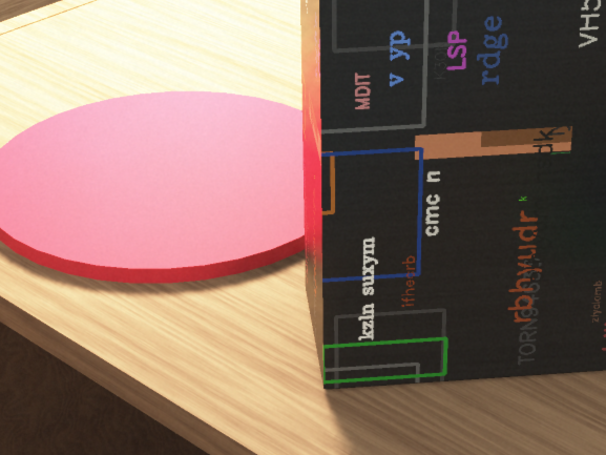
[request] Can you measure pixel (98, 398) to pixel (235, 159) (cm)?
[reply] 20.2
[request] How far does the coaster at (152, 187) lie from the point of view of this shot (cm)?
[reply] 39.2
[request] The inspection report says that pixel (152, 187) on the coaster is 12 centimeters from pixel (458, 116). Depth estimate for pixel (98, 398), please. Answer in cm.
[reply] 58.3
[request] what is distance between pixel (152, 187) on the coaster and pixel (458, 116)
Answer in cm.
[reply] 12
